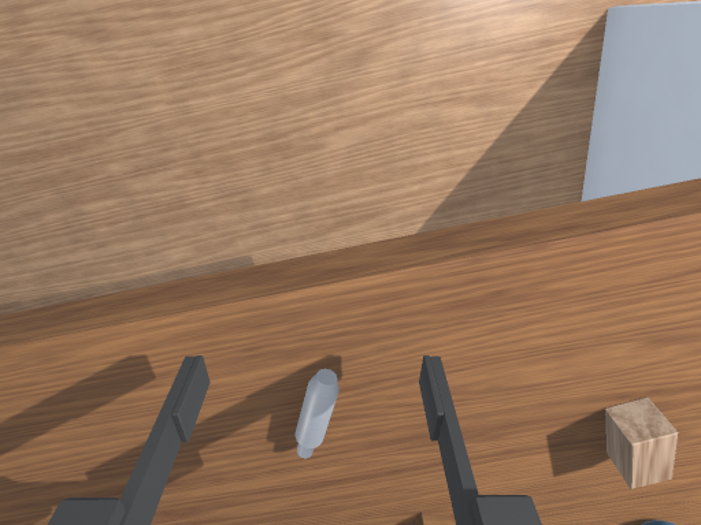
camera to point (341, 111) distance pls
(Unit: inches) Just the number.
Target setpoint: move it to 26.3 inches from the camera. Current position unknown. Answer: 30.6
